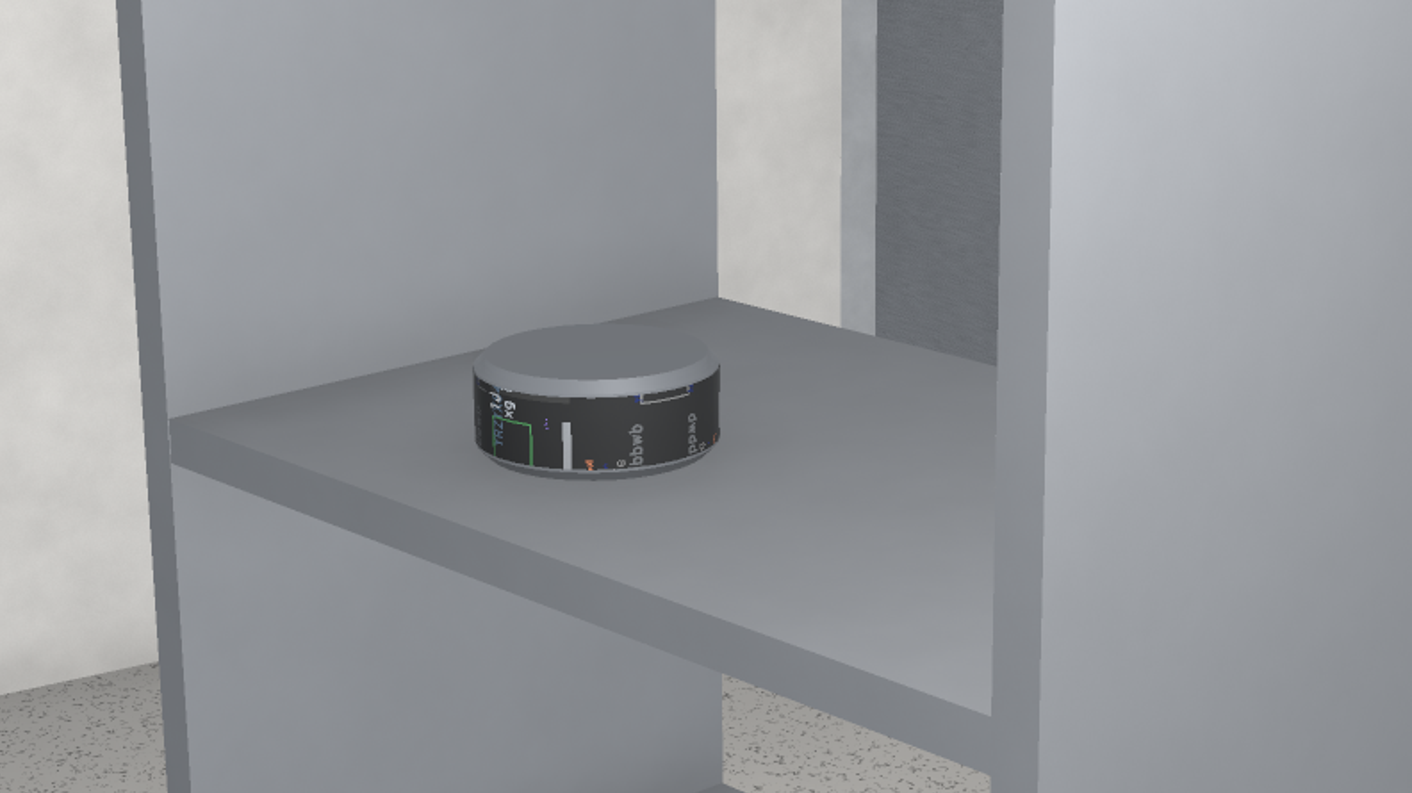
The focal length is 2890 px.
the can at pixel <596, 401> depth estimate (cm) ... 95.8
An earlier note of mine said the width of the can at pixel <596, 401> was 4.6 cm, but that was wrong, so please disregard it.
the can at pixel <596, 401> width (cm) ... 8.3
